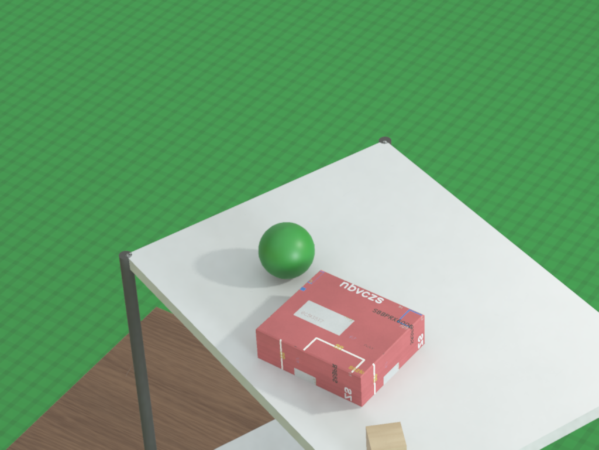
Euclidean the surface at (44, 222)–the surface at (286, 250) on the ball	7 feet
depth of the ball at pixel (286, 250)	4.5 feet
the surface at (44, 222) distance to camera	11.3 feet
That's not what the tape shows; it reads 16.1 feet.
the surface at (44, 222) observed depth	16.1 feet
